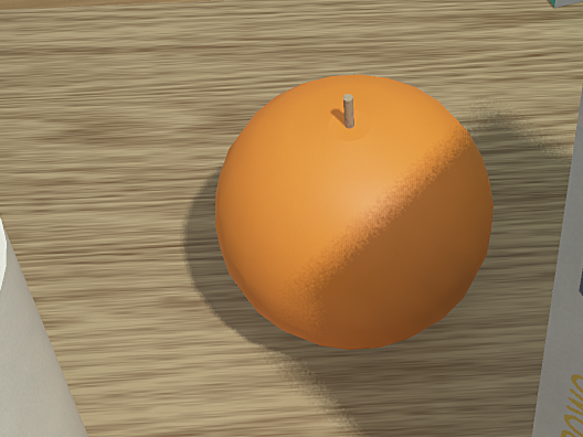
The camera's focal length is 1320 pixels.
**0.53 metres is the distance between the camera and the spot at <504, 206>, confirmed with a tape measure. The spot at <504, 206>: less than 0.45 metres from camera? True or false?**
false

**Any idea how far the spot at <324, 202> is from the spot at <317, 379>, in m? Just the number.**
0.09

